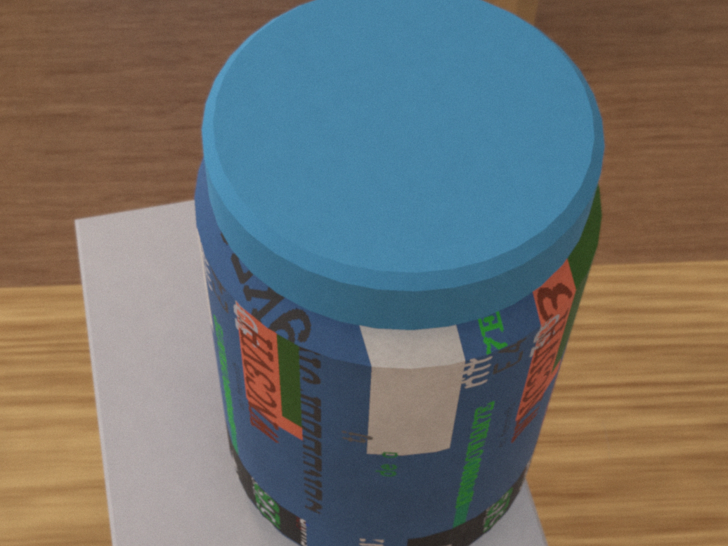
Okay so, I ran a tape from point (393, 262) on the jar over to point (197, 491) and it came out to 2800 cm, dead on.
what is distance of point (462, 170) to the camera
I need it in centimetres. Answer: 19.4 cm
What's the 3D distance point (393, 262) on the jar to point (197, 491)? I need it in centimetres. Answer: Roughly 12.1 cm. The 2800 cm figure must have the wrong number or unit.
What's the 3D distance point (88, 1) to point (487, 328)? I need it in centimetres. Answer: 174.6 cm
